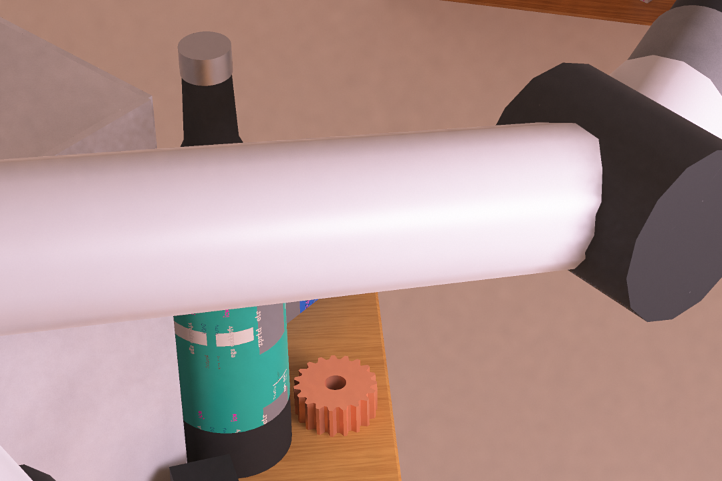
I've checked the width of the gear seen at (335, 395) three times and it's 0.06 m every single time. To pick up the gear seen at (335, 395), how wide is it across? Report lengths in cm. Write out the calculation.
Real size ~ 6.0 cm (given)
There's nothing to calculate: the width is 6.0 cm.
